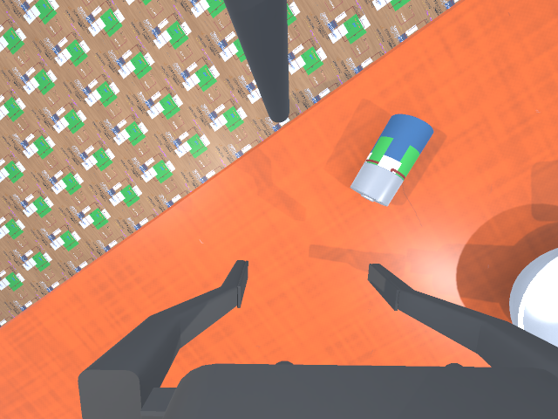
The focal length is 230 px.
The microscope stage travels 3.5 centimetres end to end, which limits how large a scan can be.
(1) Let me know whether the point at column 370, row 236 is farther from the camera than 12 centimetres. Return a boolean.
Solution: true
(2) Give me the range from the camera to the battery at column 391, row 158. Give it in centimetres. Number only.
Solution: 13
